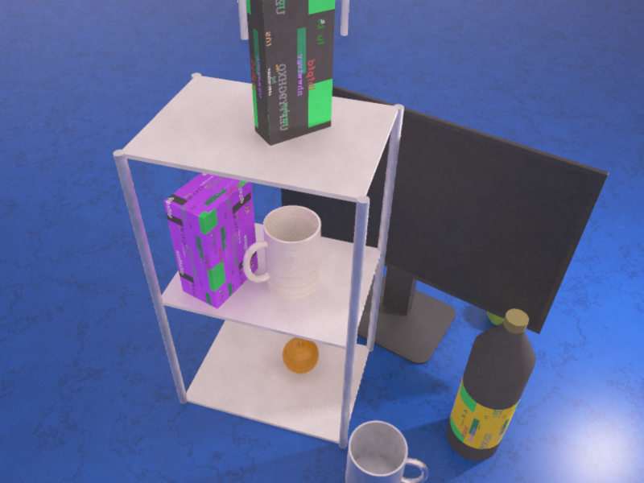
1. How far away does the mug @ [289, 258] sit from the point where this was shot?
around 79.3cm
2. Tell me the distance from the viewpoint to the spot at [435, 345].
around 110.8cm
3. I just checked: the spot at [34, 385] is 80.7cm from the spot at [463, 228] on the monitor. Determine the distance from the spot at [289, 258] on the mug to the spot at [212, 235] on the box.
around 11.2cm
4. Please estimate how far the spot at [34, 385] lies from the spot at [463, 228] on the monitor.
80.7cm
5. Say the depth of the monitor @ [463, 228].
around 93.9cm
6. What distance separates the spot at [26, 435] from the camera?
around 96.7cm
